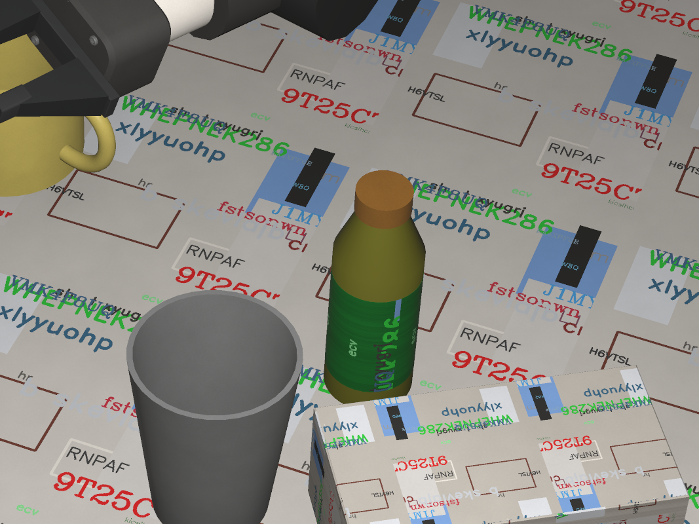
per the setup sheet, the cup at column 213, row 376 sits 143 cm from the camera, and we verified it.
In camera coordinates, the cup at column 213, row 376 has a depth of 143 cm.
